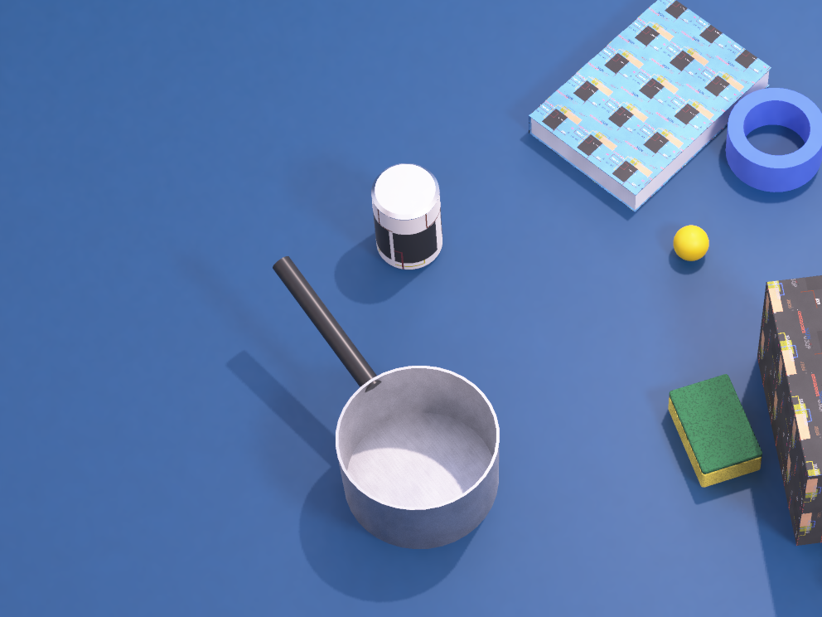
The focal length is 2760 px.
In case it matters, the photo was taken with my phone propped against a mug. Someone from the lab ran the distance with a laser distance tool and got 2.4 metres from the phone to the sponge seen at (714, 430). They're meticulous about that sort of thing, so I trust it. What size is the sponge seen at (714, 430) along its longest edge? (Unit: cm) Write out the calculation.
Distance = 240.0 cm (given)
Edge pixels: (694, 383), (735, 477)
Size in pixels = √((735 − 694)² + (477 − 383)²) = 103 px
True size = distance × size in pixels / focal length = 240.0 × 103 / 2760 = 9.0 cm
